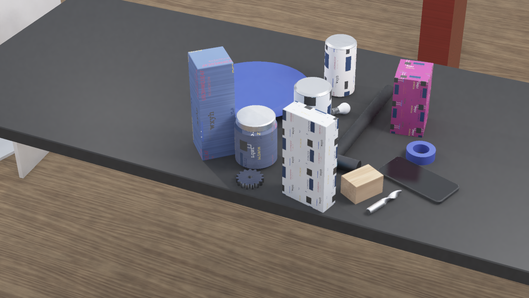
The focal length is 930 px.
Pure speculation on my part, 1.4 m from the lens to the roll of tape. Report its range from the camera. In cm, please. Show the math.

True size: about 5.4 cm
Edges: (406, 151), (434, 154)
Size in pixels = sqrt((434 - 406)^2 + (154 - 151)^2) = 28 px
Distance from the camera = focal length * true size / size in pixels = 930 * 5.4 / 28 = 179.4 cm
